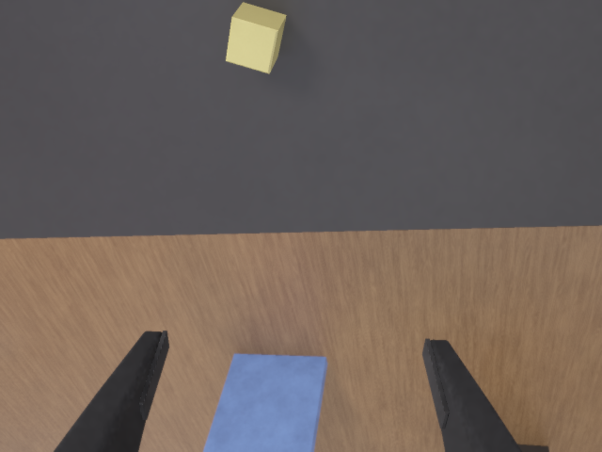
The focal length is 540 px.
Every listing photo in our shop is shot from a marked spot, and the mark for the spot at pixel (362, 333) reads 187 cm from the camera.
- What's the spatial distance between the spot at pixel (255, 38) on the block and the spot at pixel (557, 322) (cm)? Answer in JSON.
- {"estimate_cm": 168}
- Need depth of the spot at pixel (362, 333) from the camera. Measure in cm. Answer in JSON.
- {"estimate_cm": 187}
